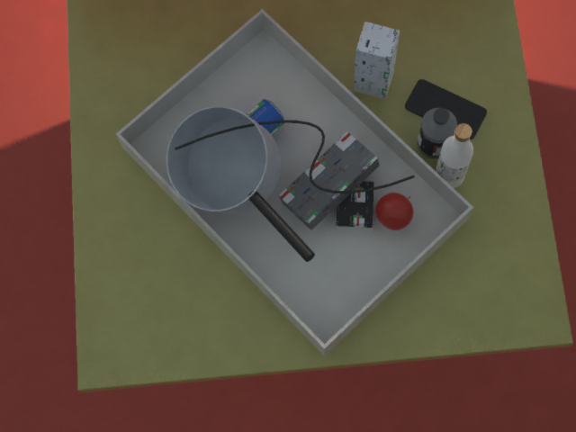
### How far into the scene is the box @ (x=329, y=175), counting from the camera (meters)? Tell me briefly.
About 2.13 m.

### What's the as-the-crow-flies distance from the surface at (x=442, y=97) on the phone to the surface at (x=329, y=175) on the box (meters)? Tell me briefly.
Just about 0.3 m.

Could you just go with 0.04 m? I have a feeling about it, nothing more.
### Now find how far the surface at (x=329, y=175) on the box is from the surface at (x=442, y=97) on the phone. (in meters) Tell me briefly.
Somewhere around 0.3 m.

